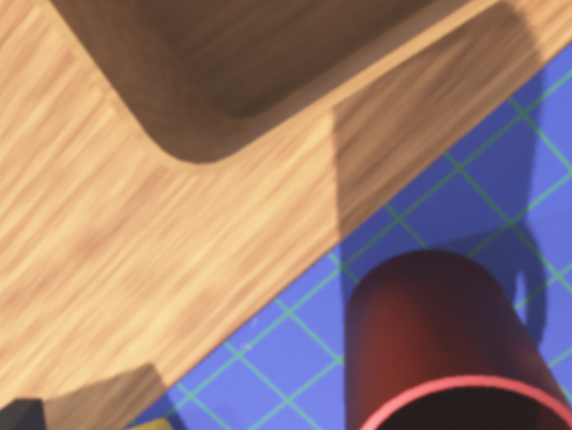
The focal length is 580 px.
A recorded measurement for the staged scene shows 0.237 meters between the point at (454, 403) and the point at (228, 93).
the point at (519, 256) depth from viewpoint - 0.35 meters
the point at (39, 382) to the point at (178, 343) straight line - 0.104 meters
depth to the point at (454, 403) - 0.372 meters
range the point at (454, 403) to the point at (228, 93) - 0.237 meters
